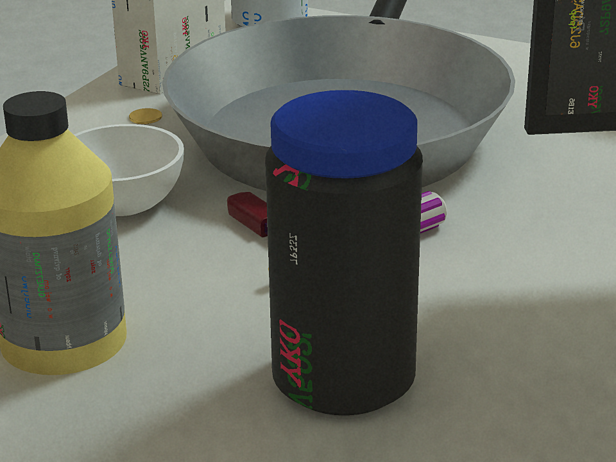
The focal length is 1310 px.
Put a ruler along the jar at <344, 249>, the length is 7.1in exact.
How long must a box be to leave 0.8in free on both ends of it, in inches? 8.7in
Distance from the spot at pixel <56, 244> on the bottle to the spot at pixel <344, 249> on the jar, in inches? Roughly 6.7in
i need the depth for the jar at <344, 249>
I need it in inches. Roughly 26.7in
